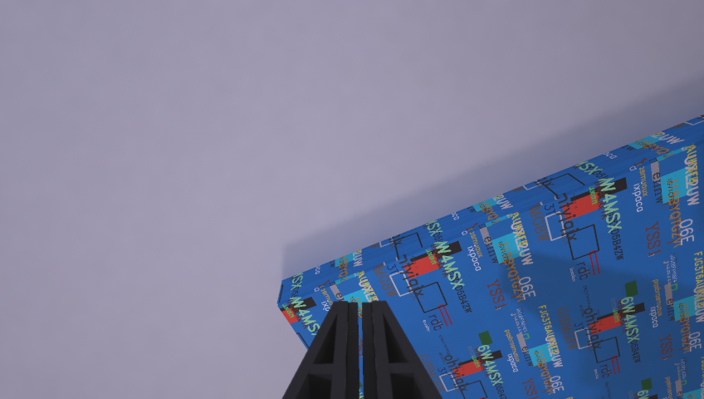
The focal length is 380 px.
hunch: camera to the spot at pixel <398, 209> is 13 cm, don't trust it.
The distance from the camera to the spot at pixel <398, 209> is 18 cm.
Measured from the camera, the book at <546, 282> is 17 cm away.
